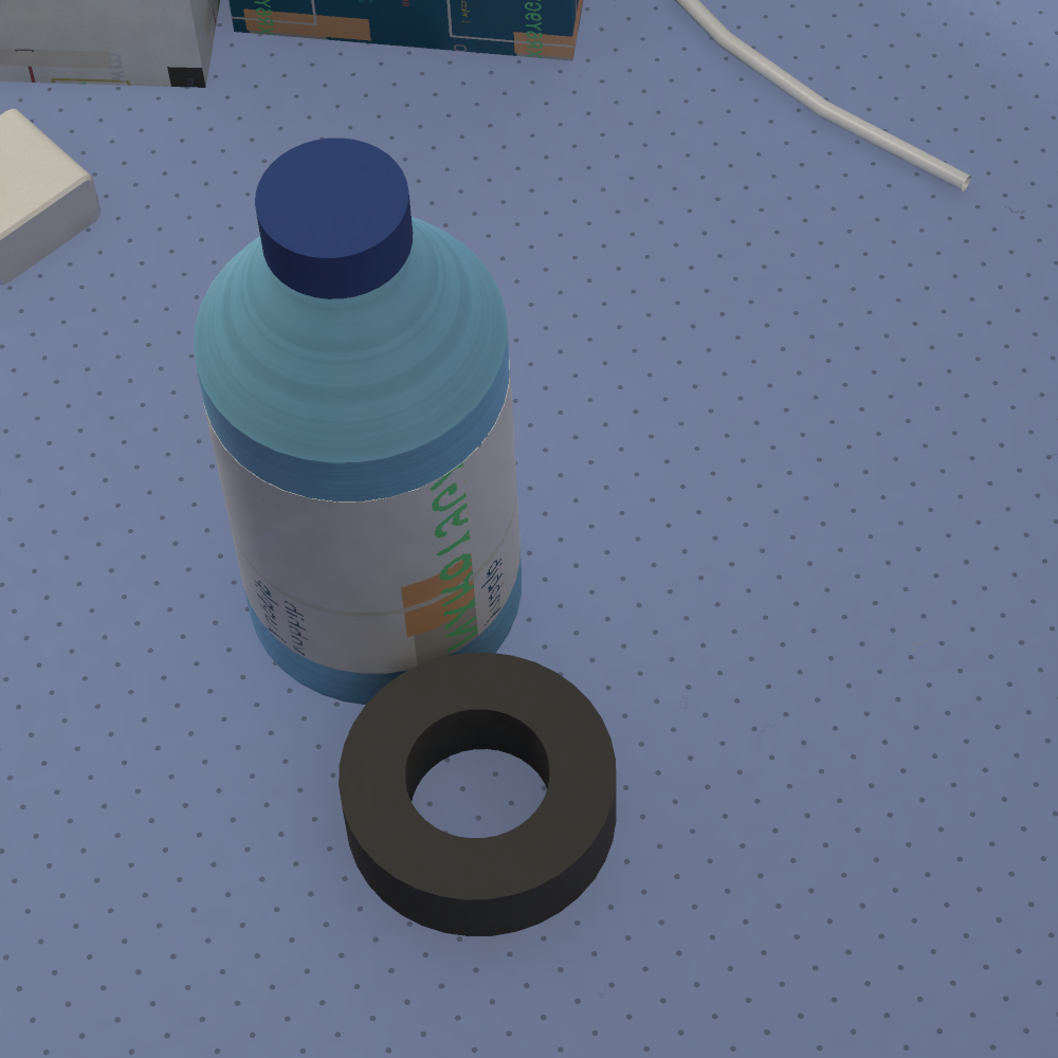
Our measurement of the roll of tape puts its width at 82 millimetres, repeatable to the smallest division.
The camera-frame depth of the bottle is 769 millimetres.
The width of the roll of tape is 82 millimetres.
